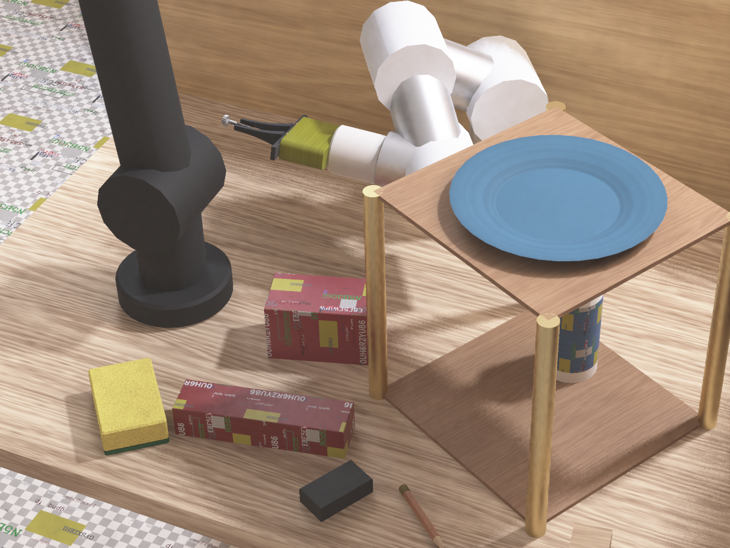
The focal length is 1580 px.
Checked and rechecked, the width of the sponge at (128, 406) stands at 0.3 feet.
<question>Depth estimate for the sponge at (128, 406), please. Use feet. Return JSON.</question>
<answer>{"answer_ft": 7.3}</answer>
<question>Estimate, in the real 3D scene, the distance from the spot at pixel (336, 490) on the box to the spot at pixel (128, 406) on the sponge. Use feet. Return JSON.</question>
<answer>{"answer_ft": 1.1}</answer>
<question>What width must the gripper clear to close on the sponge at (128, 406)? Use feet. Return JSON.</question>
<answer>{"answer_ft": 0.3}</answer>
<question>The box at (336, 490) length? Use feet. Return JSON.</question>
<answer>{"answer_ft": 0.3}</answer>
